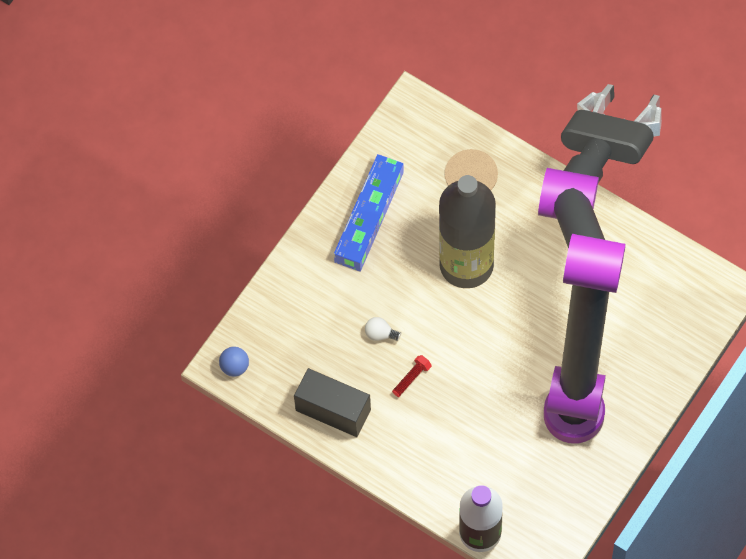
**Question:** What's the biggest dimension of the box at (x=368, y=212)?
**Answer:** 20 centimetres

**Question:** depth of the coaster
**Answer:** 526 centimetres

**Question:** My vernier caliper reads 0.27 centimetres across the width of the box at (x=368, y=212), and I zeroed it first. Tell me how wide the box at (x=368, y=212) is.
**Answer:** About 5 centimetres, going by the photo. Is 0.27 centimetres a typo?

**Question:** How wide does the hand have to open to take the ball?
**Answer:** 5 centimetres

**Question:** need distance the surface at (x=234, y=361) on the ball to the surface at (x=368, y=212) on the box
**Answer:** 34 centimetres

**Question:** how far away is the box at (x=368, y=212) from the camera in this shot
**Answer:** 519 centimetres

